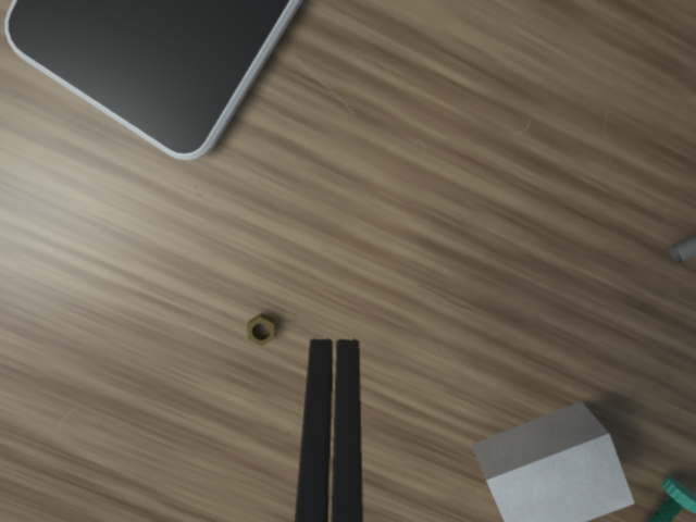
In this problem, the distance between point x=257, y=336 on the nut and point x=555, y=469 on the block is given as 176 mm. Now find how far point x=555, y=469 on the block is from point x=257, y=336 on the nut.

176 mm

